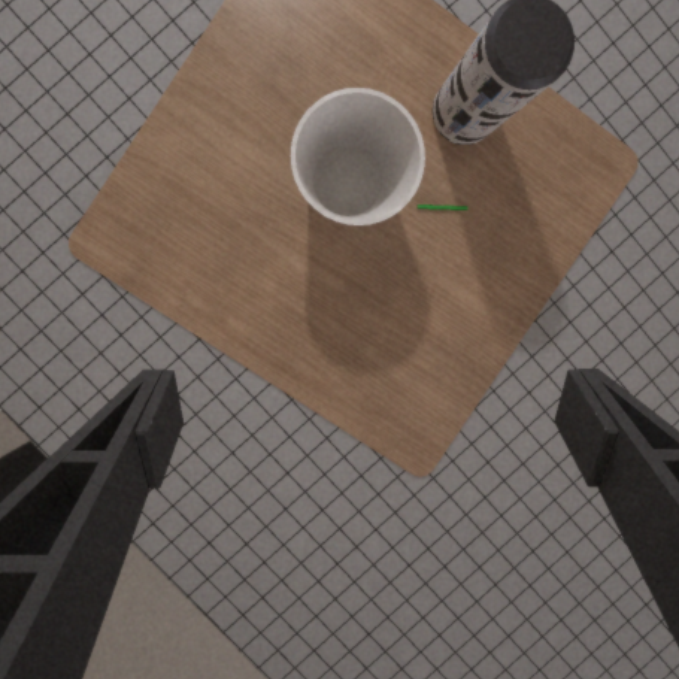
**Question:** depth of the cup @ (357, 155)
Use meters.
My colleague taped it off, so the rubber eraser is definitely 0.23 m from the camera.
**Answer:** about 0.429 m

